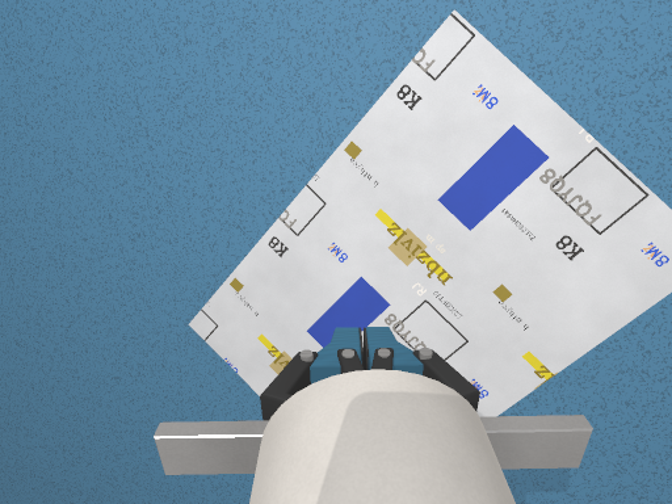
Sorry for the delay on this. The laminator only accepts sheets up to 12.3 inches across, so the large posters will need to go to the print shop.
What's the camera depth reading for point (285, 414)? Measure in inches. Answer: 4.2 inches
